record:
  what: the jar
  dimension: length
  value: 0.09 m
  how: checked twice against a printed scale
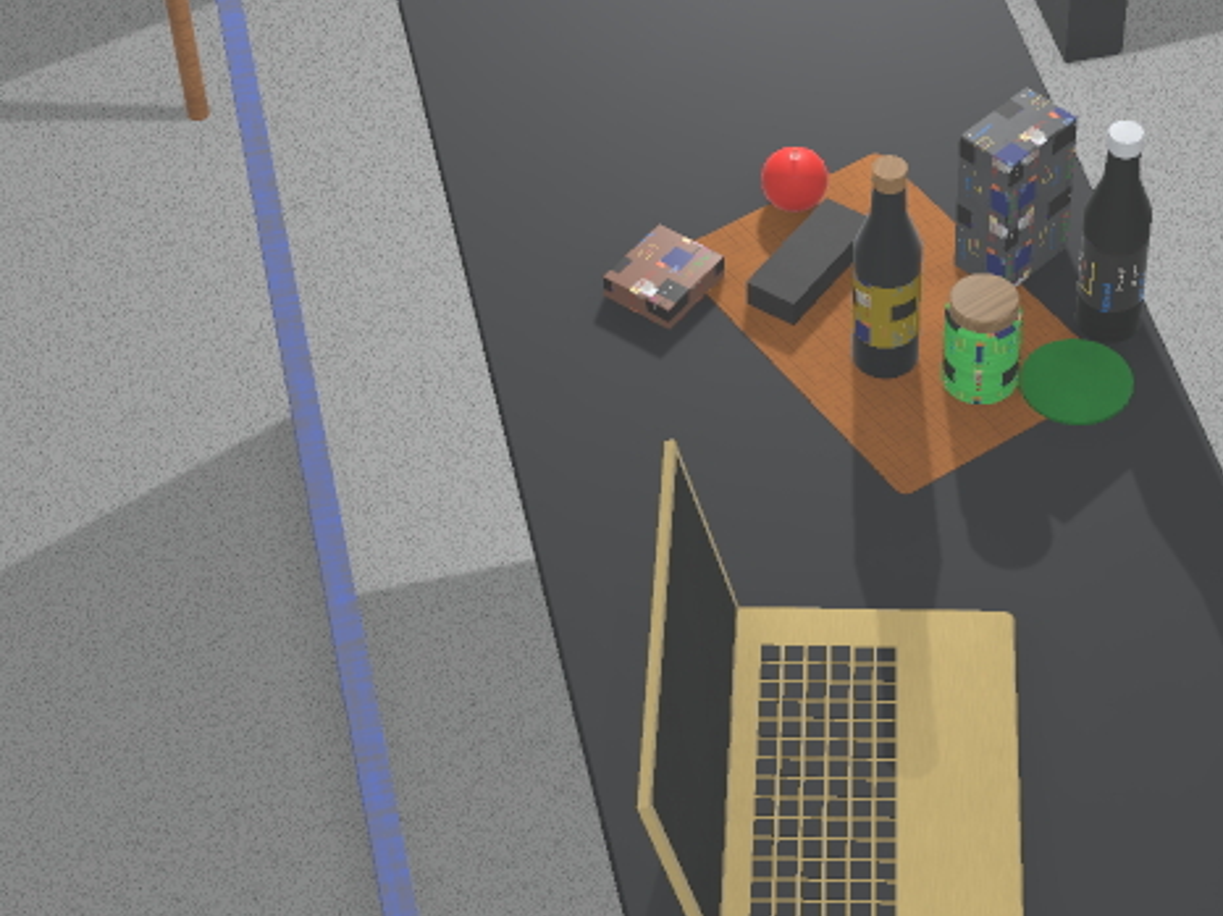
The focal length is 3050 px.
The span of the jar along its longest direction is 0.09 m.
